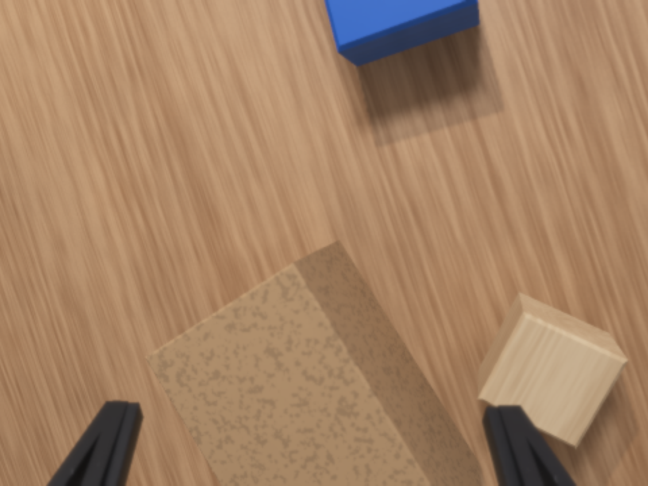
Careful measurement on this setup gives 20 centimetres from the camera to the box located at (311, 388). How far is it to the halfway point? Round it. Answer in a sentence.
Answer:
It works out to 10 centimetres.
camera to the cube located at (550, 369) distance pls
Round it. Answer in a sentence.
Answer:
It's 21 centimetres away.
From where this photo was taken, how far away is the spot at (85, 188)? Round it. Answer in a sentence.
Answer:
That's 29 centimetres.
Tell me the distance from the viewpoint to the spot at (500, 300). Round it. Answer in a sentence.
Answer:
It's 25 centimetres away.
